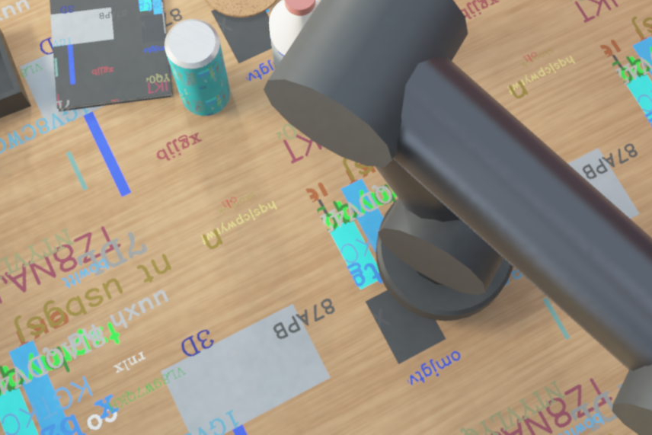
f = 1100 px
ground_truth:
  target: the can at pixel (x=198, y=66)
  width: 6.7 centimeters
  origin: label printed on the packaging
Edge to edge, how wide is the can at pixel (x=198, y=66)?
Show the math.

Actual span = 6.7 cm, as given
Answer: 6.7 cm
